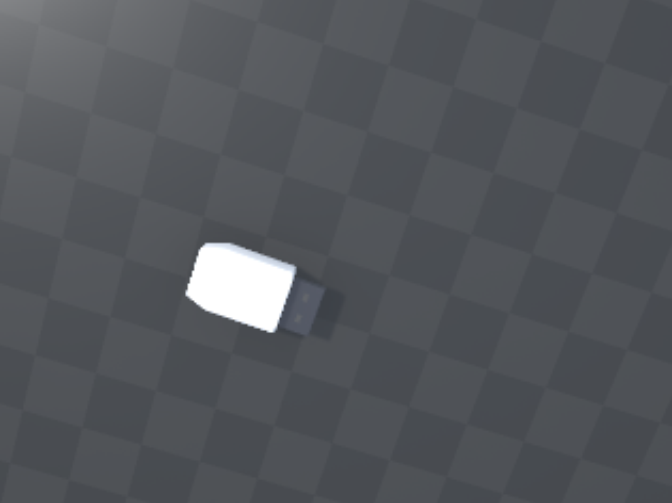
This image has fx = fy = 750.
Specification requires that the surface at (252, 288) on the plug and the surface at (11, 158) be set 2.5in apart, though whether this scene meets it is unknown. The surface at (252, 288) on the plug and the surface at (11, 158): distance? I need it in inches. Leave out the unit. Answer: 2.9
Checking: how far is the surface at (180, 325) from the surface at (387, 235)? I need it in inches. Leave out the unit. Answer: 2.5
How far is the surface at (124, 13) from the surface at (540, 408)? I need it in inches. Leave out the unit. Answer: 6.1
